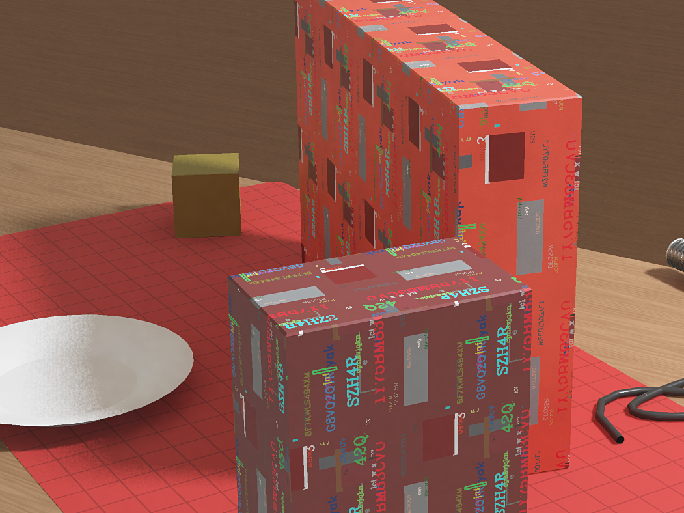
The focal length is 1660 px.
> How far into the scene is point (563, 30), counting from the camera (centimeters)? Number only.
457.7
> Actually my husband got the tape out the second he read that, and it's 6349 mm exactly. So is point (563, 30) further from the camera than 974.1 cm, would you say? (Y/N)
N
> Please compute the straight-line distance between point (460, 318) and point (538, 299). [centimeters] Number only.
29.5
